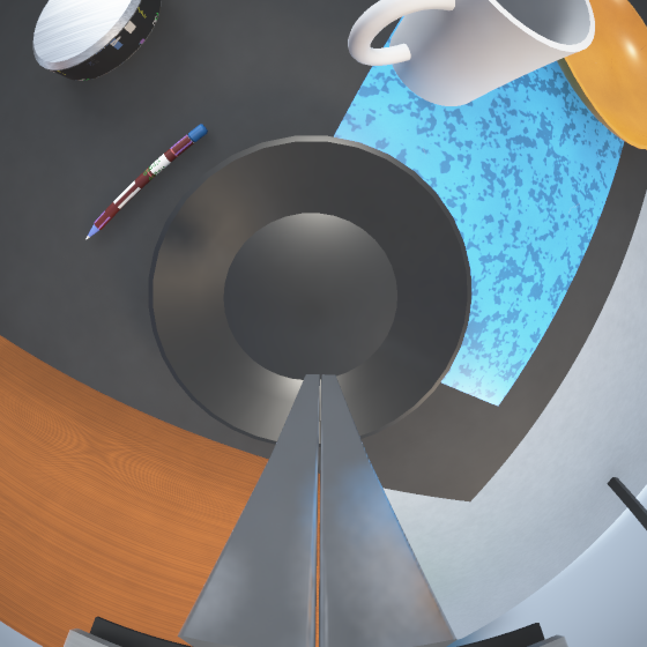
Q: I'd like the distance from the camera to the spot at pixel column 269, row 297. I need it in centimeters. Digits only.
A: 19.1
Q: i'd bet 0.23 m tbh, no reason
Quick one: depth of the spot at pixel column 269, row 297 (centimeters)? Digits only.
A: 19.1
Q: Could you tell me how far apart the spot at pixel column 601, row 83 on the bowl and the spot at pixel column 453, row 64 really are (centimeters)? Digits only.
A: 18.4
